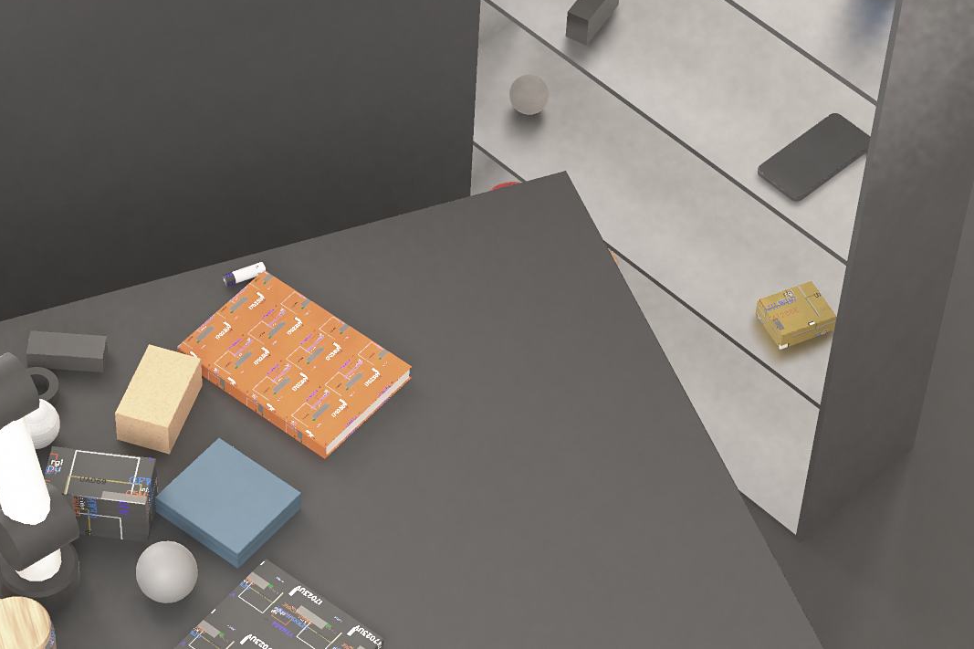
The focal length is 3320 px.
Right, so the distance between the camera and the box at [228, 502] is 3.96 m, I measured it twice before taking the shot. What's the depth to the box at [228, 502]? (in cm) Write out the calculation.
Distance from the camera ~ 396.0 cm (from the question)
Answer: 396.0 cm
